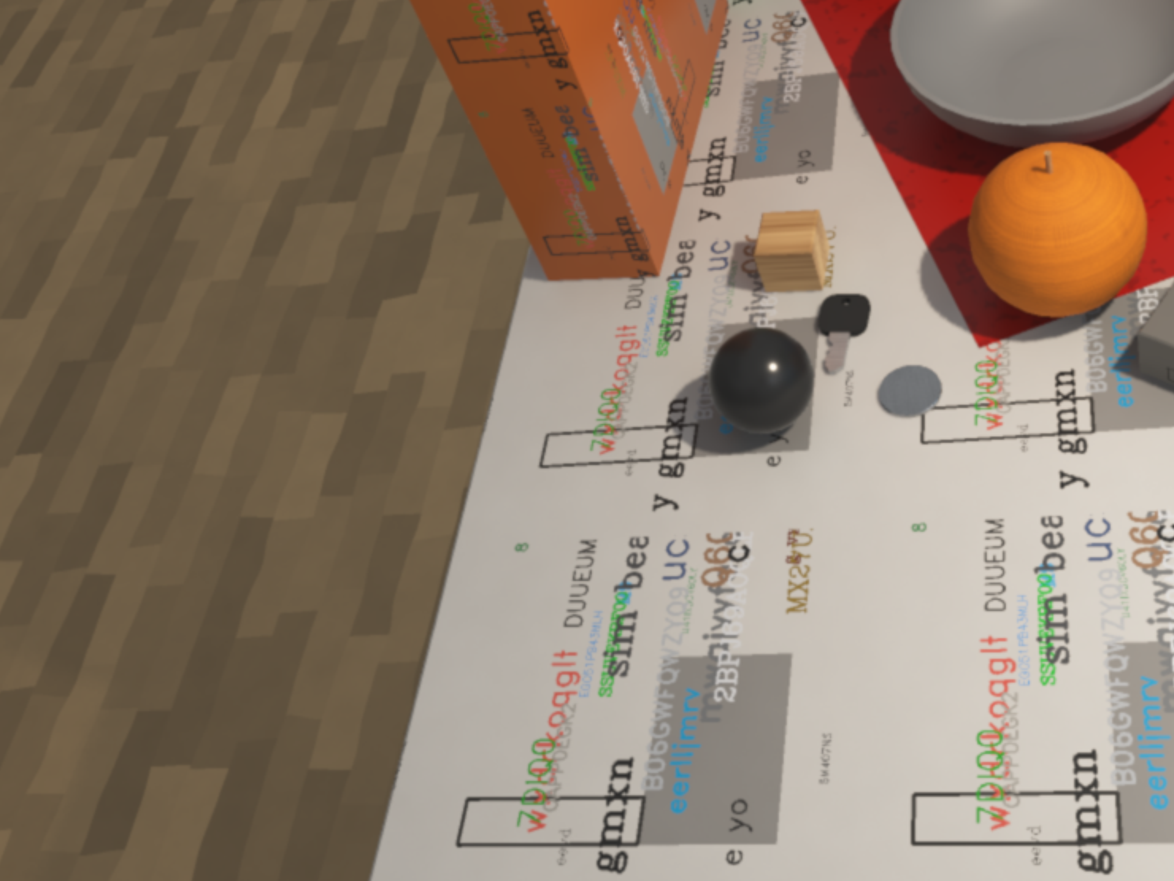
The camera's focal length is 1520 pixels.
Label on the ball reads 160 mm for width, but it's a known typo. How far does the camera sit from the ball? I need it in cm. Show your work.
Physical size ≈ 4.1 cm
Endpoints: (708, 380), (813, 380)
Size in the image = 813 − 708 = 105 px
Distance = focal length × physical size ÷ size in the image = 1520 × 4.1 ÷ 105 = 59.4 cm
